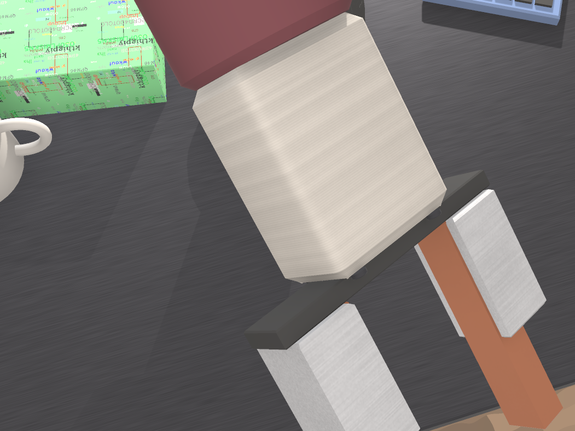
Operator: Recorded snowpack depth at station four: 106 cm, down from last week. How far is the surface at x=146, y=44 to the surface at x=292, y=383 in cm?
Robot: 52.4 cm
